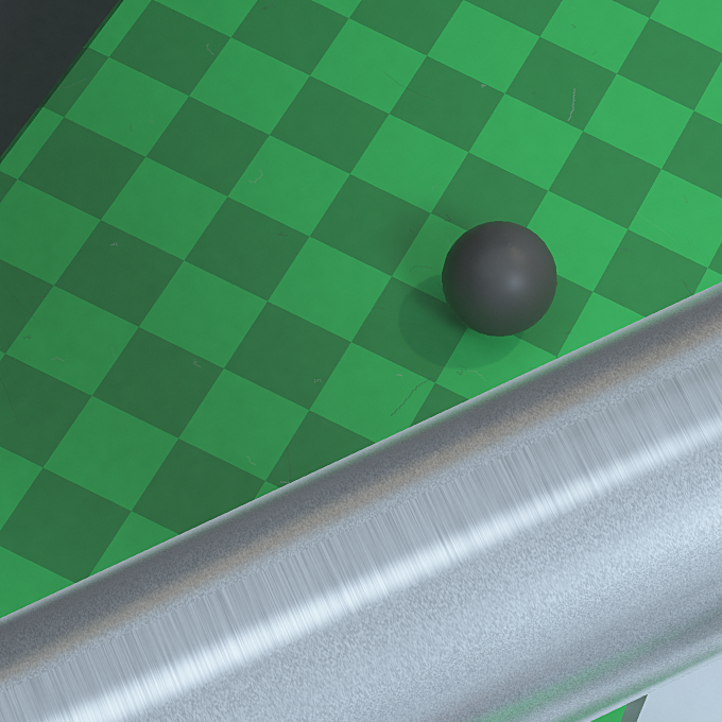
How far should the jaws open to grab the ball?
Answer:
3.4 cm.
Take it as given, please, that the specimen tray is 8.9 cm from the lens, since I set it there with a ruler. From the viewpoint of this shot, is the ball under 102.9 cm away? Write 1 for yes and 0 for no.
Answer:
1
